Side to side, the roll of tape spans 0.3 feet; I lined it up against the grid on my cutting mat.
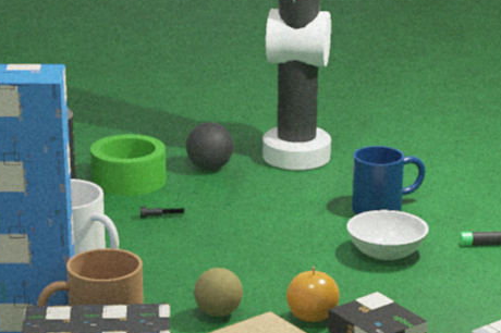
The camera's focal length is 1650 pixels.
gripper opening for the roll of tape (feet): 0.3
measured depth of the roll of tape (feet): 6.8
